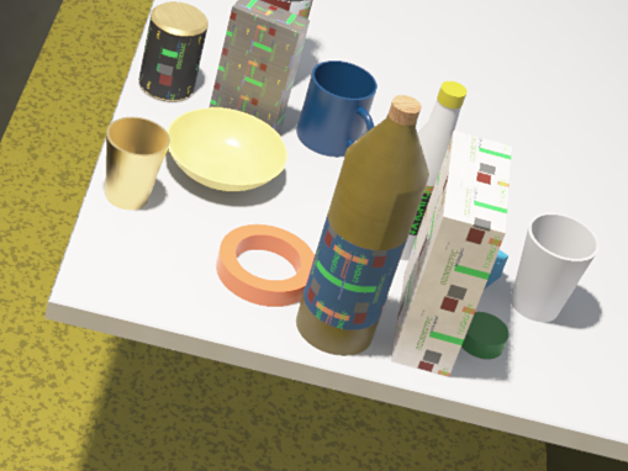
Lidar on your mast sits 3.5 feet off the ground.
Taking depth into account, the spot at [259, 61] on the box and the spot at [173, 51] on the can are 0.4 feet apart.
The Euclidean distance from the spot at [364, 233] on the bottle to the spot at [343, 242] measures 0.1 feet.
